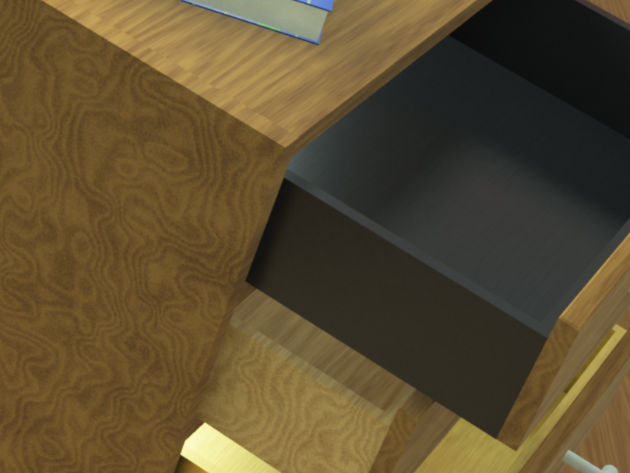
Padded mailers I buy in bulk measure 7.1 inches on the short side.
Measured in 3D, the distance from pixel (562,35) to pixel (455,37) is 3.1 inches.
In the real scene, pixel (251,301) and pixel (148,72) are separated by 9.6 inches, point to point.
